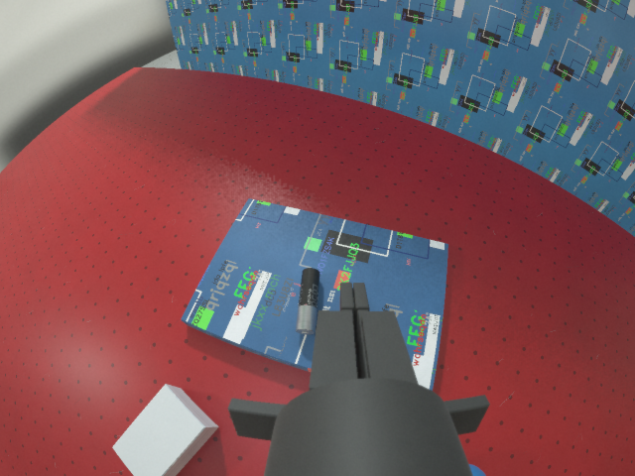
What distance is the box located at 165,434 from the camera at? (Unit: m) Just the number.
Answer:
0.142
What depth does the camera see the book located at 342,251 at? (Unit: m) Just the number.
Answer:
0.242
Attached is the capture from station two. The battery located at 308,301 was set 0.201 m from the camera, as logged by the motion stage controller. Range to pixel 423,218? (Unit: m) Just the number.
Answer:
0.278
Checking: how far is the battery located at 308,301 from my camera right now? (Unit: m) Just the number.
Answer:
0.201
